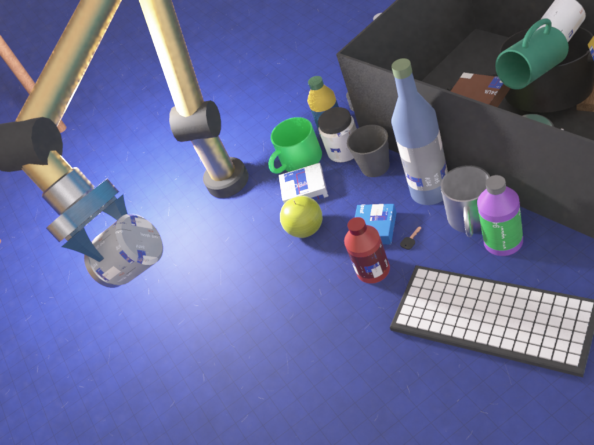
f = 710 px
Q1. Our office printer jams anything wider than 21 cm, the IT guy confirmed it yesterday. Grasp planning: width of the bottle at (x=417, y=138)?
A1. roughly 7.3 cm

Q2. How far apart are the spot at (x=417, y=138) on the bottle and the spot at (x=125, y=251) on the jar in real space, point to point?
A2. roughly 51.8 cm

